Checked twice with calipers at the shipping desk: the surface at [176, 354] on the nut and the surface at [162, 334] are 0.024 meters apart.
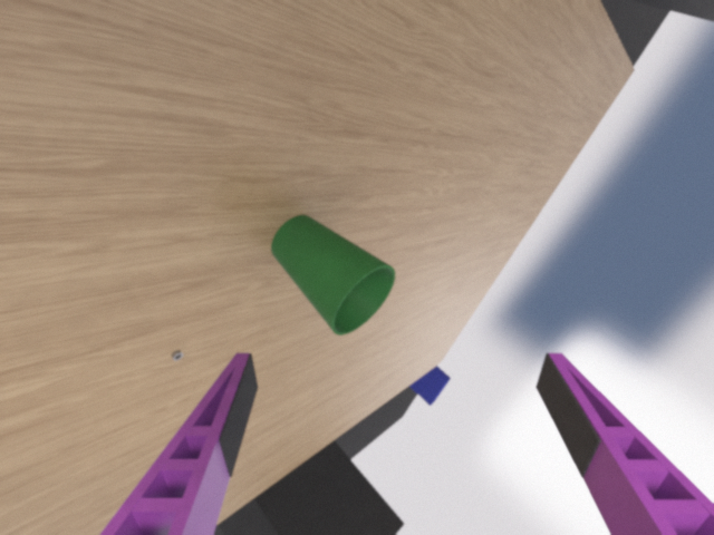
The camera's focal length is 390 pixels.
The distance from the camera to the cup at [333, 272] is 0.246 meters.
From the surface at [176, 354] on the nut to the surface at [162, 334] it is 0.024 meters.
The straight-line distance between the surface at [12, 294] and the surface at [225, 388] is 0.163 meters.
